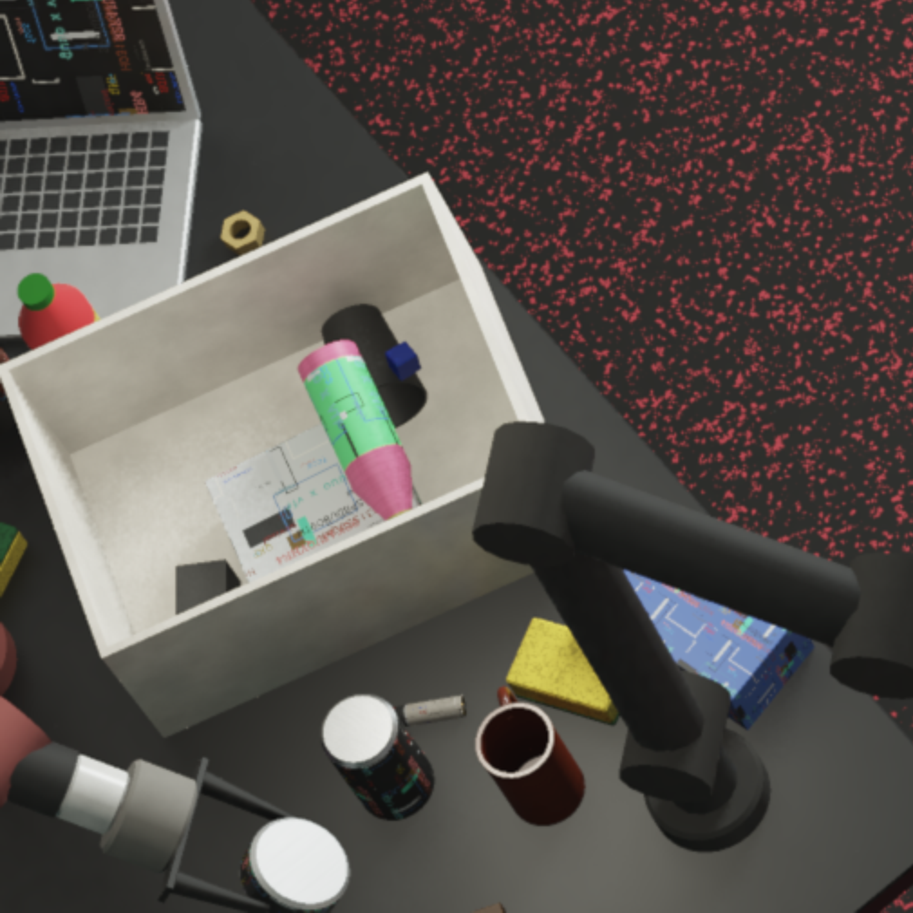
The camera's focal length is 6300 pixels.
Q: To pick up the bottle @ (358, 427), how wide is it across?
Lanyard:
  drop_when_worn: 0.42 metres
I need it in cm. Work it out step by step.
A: Depth: about 528.8 cm
Endpoints: (331, 445), (388, 418)
Apparent size = sqrt((388 - 331)^2 + (445 - 418)^2) = 63 px
True size = depth * apparent size / focal length = 528.8 * 63 / 6300 = 5.3 cm
